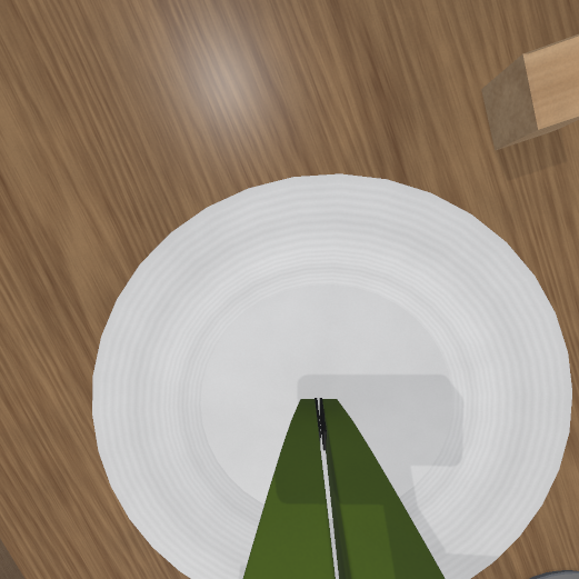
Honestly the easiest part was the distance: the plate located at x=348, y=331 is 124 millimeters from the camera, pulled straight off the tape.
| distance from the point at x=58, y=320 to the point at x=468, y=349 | 169 millimeters |
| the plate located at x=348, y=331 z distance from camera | 124 millimeters |
